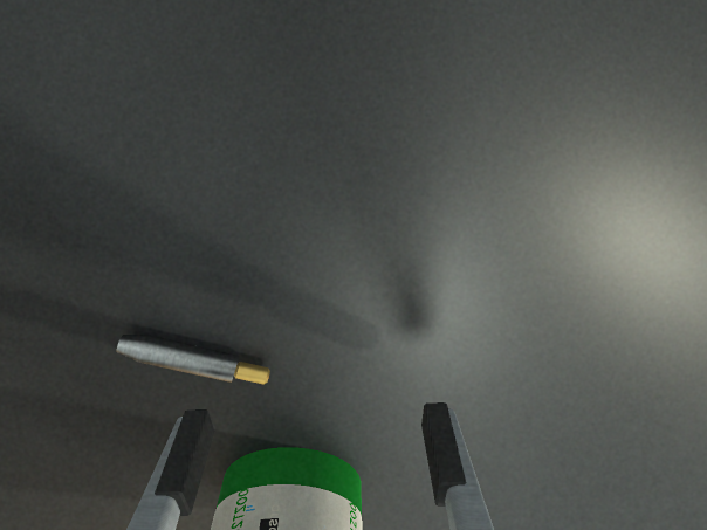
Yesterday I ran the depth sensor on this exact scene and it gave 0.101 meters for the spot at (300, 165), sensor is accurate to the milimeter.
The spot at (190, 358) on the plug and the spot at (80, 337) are 0.037 meters apart.
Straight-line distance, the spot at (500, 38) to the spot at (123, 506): 0.241 meters.
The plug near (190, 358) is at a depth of 0.131 meters.
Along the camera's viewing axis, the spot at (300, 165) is 0.101 meters out.
